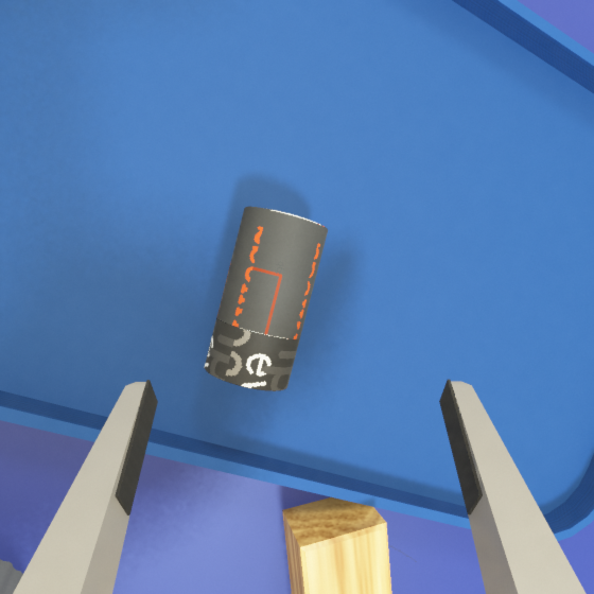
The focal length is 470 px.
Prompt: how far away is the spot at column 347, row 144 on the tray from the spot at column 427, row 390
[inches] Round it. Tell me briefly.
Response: Roughly 4 inches in a straight line.

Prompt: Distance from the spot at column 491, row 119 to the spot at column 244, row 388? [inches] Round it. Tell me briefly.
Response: approx 5 inches

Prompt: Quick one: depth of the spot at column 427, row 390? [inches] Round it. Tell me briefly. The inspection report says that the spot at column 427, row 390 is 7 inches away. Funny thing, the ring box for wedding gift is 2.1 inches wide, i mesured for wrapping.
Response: 7 inches from the camera.

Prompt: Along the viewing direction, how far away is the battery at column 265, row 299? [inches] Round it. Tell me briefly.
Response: Depth: 5 inches.

